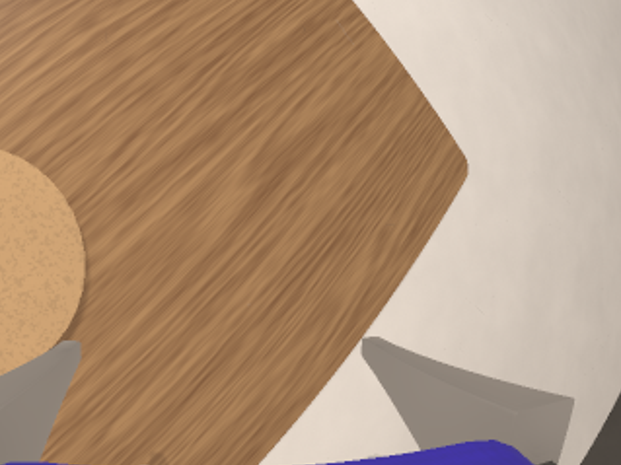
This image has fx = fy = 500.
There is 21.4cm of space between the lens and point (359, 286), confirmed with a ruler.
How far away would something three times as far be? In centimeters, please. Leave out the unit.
64.2

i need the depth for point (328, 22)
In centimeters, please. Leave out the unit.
21.6

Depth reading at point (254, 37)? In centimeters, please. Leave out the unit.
19.3

